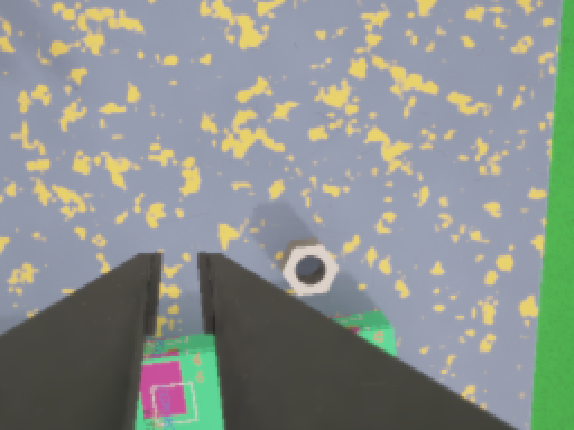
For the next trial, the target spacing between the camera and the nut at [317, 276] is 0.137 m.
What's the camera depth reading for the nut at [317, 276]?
0.178 m
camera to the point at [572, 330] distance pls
1.207 m
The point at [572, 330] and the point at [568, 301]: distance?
0.064 m
